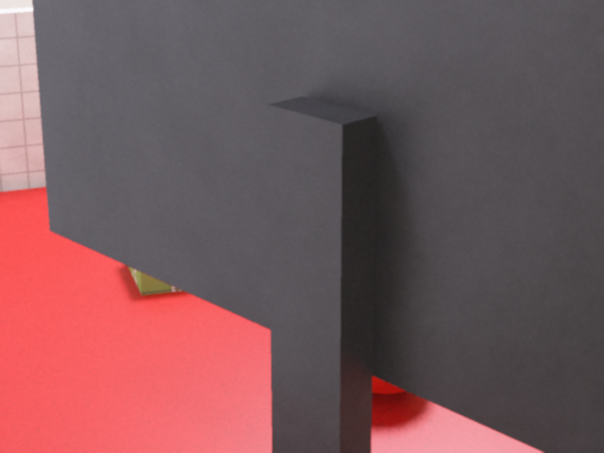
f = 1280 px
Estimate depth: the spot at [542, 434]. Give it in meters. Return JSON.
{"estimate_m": 0.619}
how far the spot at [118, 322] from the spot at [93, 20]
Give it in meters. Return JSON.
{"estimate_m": 0.35}
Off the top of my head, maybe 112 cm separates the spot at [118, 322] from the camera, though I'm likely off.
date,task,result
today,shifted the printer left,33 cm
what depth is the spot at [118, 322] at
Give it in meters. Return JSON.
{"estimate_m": 1.09}
